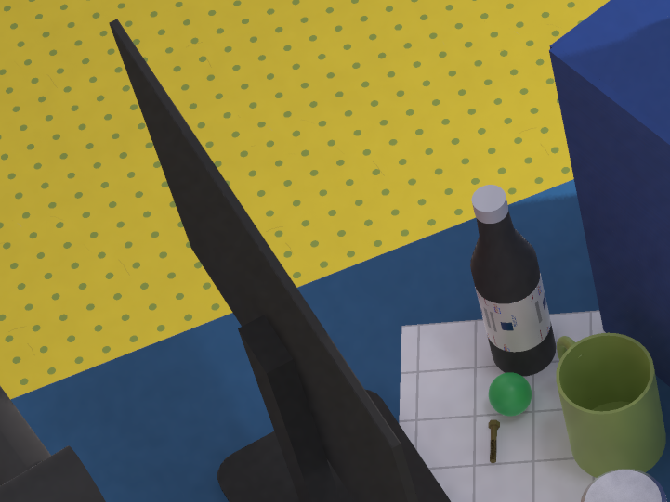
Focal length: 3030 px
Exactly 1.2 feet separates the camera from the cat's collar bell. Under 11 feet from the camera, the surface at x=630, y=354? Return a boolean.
true
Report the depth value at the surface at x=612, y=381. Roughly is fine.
about 9 feet
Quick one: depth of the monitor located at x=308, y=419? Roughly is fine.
about 8 feet
